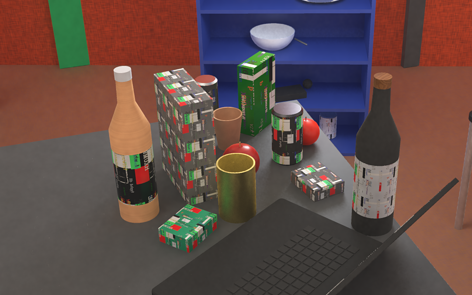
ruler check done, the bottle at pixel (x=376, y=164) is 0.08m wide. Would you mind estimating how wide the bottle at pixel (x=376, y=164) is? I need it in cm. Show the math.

True size = 8.0 cm (from the question)
Answer: 8.0 cm
